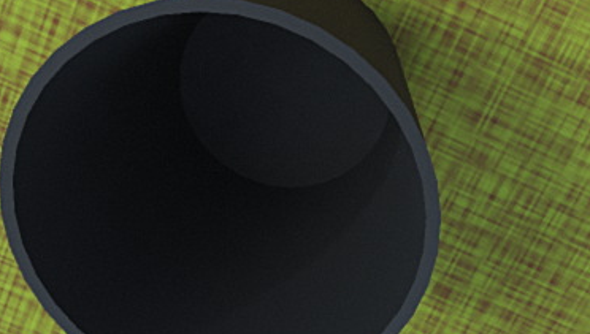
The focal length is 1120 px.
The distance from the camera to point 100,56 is 24 cm.
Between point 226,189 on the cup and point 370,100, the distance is 5 cm.
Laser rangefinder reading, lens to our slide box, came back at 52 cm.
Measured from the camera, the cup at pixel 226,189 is 31 cm away.
